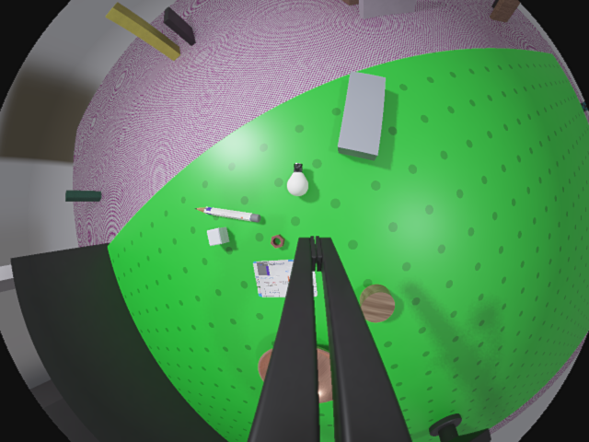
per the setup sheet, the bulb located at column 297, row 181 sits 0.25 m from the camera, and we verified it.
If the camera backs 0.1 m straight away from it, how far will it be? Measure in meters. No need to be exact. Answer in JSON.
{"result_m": 0.35}
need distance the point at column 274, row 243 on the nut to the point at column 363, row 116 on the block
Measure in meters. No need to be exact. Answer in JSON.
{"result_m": 0.22}
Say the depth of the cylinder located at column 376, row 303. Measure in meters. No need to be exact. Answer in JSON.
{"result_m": 0.23}
